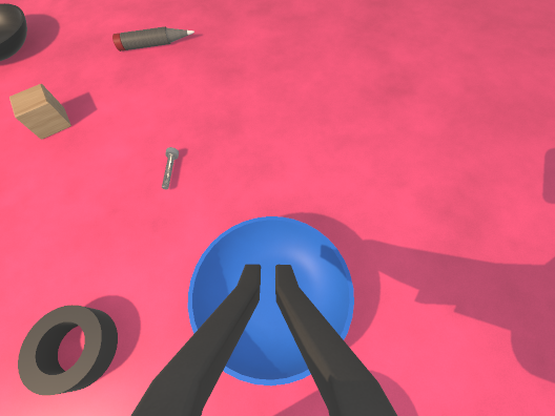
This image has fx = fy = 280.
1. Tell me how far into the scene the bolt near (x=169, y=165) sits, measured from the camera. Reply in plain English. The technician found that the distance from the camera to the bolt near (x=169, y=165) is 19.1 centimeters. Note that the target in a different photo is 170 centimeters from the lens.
The stated value is 19.1 centimeters.
